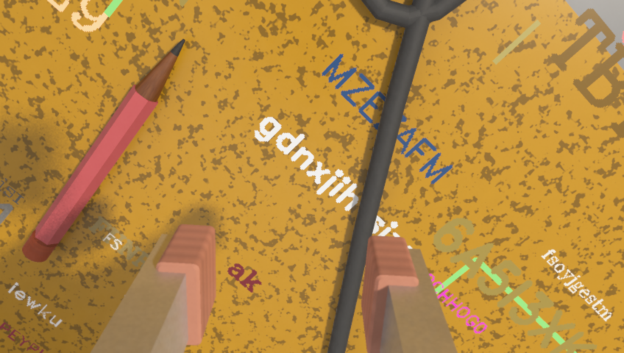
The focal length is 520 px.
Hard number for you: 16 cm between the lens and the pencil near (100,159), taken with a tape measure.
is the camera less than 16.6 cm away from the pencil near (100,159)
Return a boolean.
true
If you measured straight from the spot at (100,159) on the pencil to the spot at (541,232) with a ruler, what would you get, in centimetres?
approx. 14.4 cm
